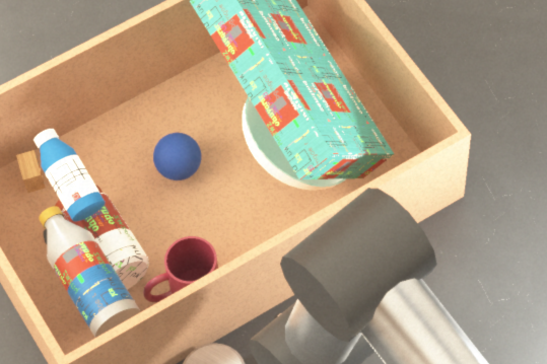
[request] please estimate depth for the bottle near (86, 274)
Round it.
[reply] 7 feet from the camera.
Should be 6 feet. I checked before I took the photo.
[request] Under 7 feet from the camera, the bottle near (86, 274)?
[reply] Yep.
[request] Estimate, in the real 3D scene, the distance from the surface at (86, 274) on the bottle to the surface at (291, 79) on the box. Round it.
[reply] 1 foot
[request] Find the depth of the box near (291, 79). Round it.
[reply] Depth: 6 feet.
